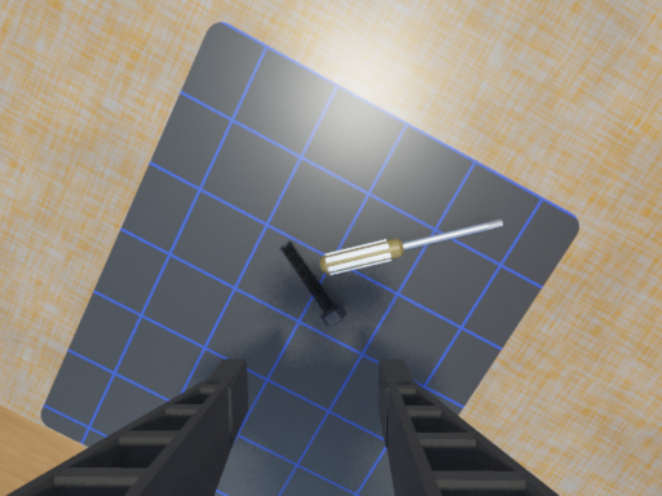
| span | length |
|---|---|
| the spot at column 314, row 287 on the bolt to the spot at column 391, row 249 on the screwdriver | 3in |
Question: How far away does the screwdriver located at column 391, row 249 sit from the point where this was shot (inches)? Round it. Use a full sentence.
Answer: The scene depth at the screwdriver located at column 391, row 249 is 14in.

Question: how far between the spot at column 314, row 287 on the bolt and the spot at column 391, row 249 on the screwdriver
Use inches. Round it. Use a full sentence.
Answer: The vector from the spot at column 314, row 287 on the bolt to the spot at column 391, row 249 on the screwdriver has a length of 3in.

